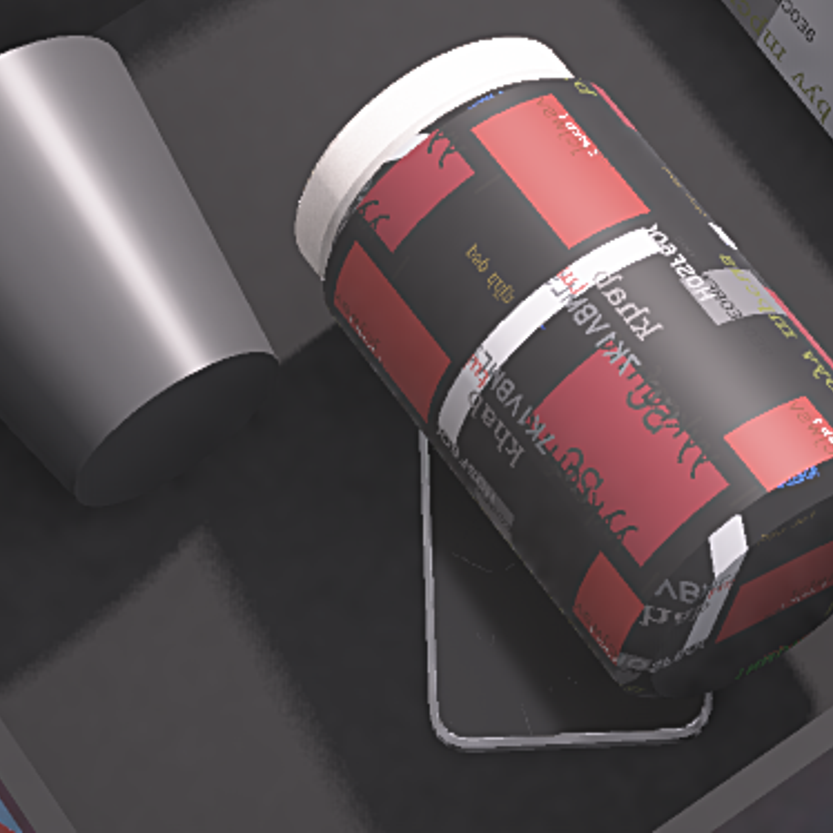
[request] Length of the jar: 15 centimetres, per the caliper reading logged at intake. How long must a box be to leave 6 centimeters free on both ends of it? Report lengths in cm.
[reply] 27 centimeters
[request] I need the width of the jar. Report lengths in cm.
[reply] 7.7 centimeters
